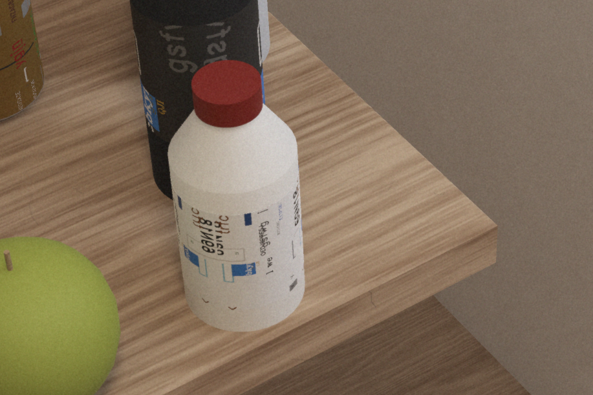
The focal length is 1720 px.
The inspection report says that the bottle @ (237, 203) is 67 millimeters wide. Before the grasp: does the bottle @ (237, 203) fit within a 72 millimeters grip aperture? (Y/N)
Y.
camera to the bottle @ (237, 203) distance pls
887 millimeters.
